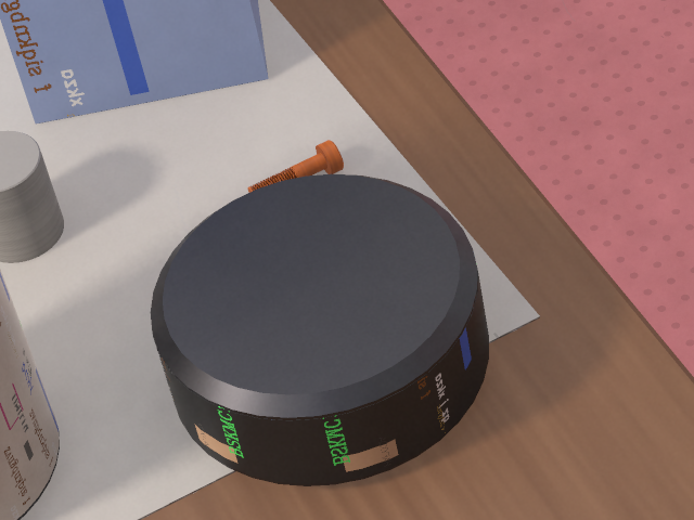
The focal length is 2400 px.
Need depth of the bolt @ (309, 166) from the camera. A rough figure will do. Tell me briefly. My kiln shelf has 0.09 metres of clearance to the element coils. Depth: 0.68 metres.
